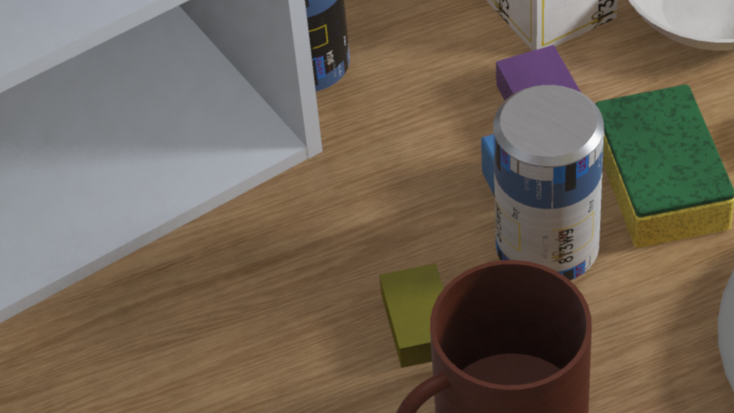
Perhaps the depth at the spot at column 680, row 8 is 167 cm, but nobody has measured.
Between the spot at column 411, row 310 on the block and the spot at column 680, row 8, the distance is 33 cm.
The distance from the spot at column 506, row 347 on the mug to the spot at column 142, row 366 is 23 cm.
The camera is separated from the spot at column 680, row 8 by 143 cm.
